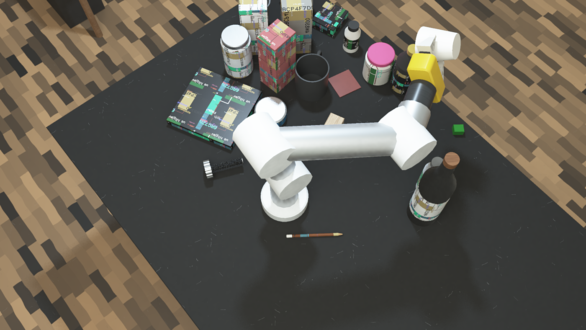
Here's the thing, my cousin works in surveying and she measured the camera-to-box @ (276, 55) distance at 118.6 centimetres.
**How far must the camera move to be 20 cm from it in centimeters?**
98.6 cm

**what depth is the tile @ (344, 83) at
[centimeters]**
about 131.9 cm

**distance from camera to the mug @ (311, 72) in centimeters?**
about 132.5 cm

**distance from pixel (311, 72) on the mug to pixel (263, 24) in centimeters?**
about 15.7 cm

